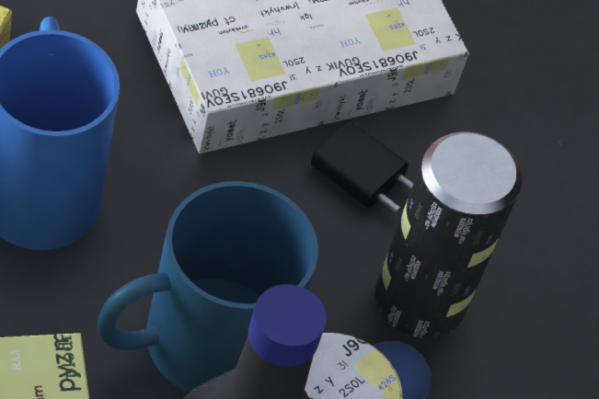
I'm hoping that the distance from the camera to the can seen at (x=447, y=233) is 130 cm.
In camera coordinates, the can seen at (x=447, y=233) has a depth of 119.4 cm.
